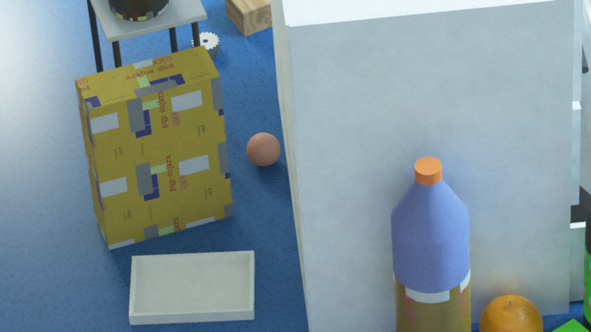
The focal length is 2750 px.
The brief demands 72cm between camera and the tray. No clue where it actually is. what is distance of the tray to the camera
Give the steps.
Actual size ≈ 15.0 cm
Opposite edges: (130, 290), (253, 285)
Size in the image = √((253 - 130)² + (290 - 285)²) = 123 px
Distance from the camera = focal length · actual size / size in the image = 2750 · 15.0 / 123 = 335.4 cm
